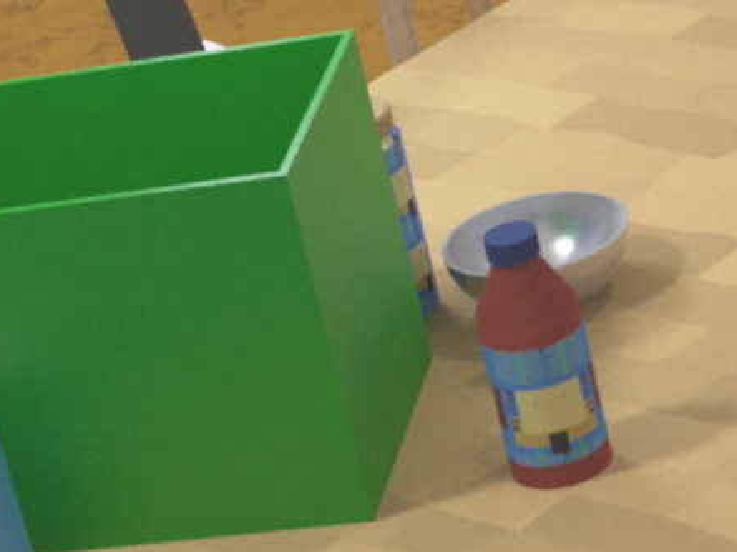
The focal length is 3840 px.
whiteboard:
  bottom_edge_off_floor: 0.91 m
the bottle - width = 0.06 m
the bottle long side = 0.15 m
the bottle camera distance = 2.12 m
